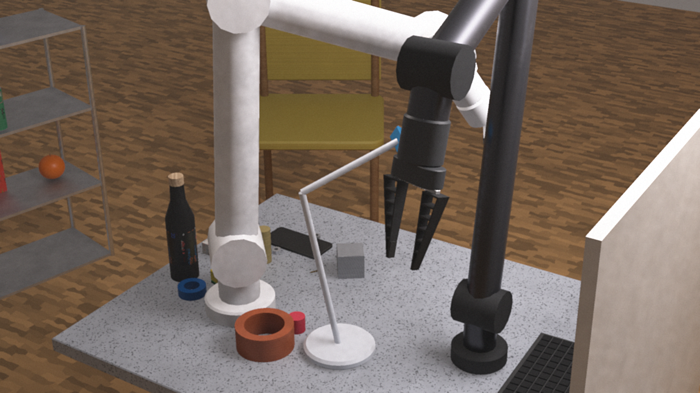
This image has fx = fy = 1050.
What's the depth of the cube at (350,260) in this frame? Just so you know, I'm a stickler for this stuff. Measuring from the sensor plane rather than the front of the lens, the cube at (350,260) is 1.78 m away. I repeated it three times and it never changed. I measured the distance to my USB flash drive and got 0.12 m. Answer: 1.78 m
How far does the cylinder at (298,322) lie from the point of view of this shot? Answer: 1.64 m
